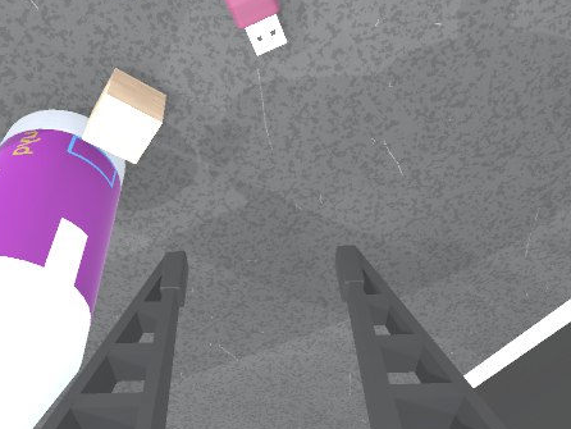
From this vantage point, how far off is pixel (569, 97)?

212 millimeters.

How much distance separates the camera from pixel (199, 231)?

235 millimeters.

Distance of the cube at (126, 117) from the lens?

165 millimeters.

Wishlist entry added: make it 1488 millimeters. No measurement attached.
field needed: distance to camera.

165 millimeters.

